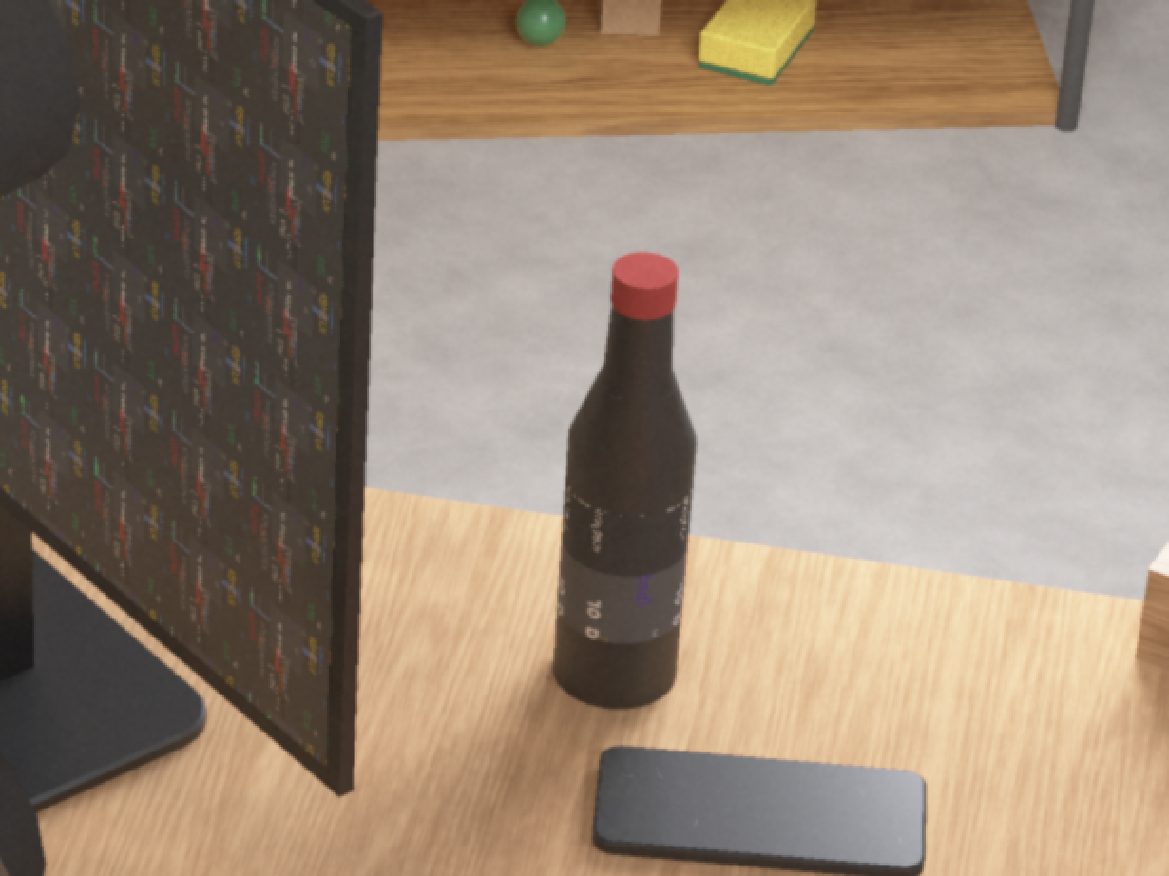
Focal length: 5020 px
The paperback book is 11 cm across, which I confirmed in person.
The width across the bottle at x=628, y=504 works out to 6 cm.
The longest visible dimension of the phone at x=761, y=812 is 15 cm.
